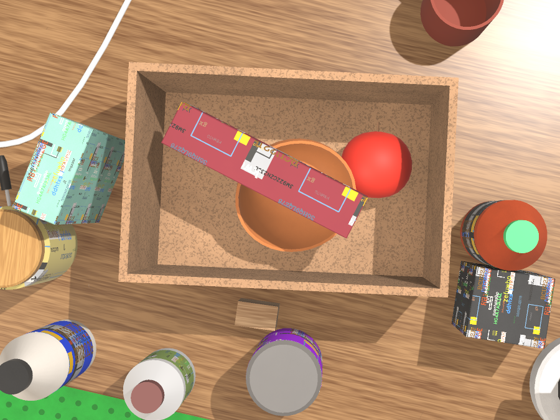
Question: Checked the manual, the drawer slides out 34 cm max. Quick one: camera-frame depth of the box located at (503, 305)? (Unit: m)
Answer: Approx. 0.974 m.

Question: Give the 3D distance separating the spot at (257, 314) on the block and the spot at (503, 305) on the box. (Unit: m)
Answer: Approx. 0.254 m.

